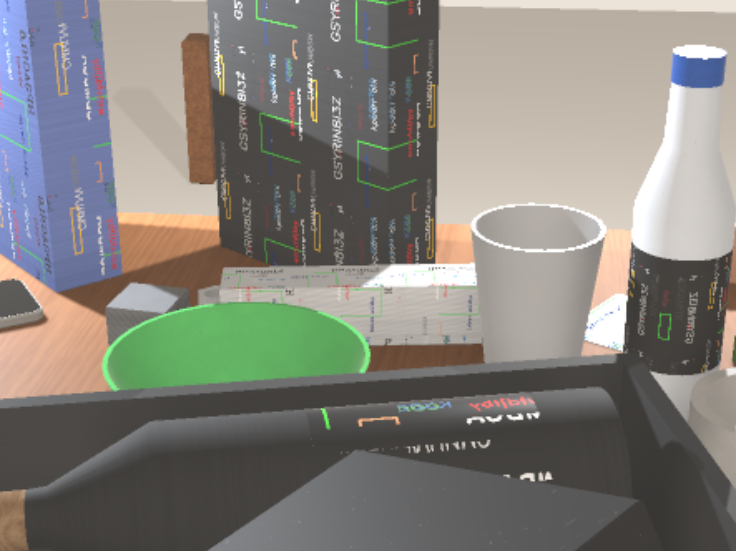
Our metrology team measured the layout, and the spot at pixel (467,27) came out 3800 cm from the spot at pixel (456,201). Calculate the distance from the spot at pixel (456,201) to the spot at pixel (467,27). About 178.9 cm, going by the photo. Is 3800 cm a typo?
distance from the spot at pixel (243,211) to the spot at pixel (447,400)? Straight line: 44.2 cm.
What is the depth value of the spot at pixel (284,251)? Maybe 110.5 cm.
